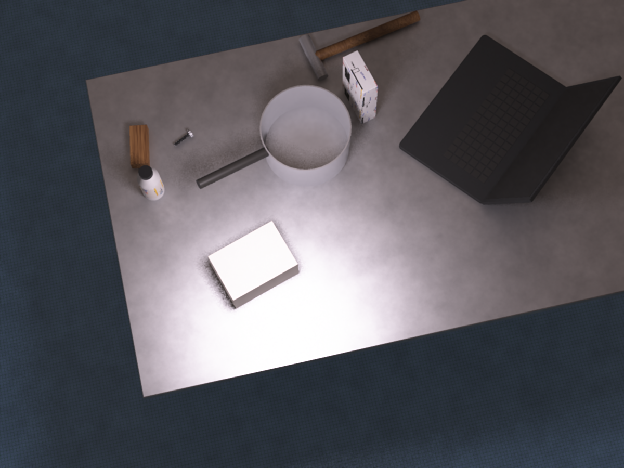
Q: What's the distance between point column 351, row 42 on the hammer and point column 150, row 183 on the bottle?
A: 0.58 m
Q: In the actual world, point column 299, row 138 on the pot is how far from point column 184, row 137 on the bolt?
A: 0.26 m
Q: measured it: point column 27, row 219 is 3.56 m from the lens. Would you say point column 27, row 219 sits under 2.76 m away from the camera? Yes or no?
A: no
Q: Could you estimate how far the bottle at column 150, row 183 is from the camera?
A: 2.63 m
